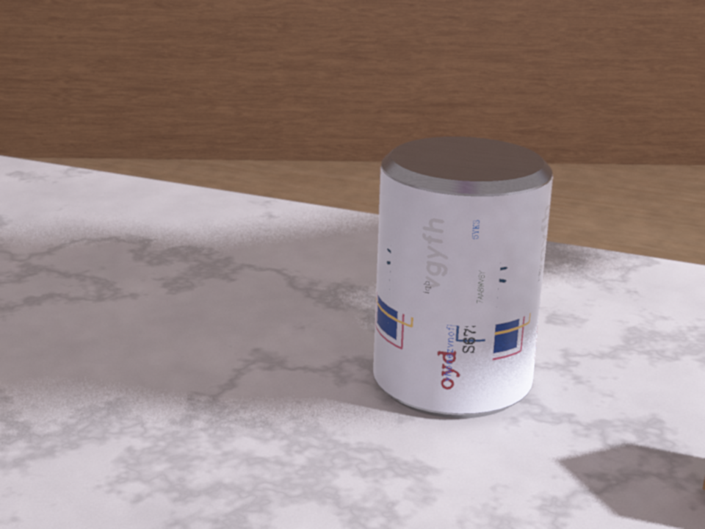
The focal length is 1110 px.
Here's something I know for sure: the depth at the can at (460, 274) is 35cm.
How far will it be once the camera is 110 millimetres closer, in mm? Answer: 240 millimetres
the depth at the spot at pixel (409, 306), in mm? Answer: 361 millimetres
